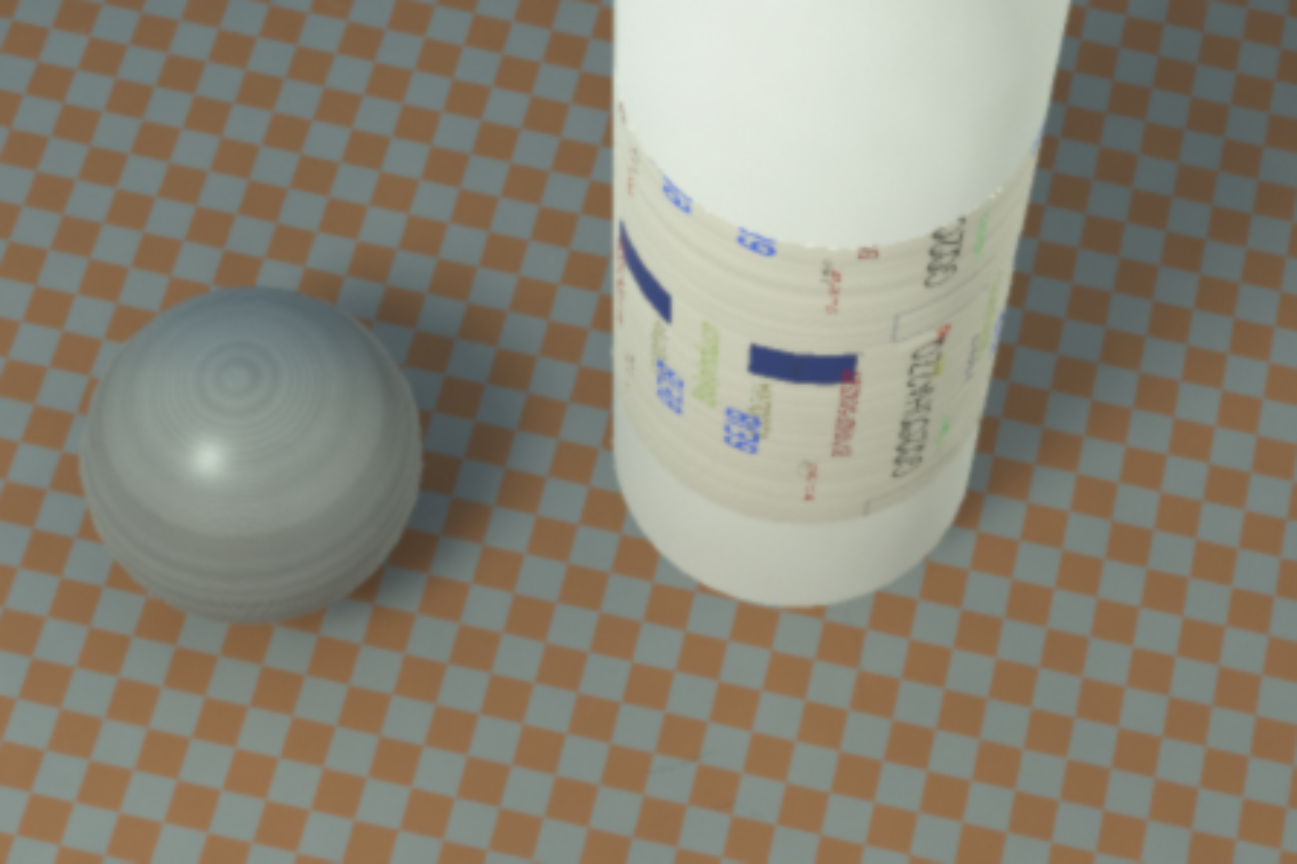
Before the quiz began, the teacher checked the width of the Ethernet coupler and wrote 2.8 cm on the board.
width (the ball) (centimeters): 6.4
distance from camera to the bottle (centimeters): 52.9
